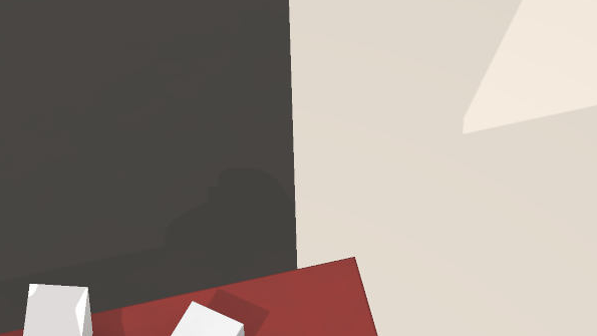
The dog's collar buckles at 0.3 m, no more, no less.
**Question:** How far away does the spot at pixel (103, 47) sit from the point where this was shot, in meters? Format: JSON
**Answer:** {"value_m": 3.84}

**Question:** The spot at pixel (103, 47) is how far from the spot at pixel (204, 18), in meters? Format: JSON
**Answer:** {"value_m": 0.09}

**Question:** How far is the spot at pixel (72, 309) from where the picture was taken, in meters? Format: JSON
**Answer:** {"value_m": 3.58}

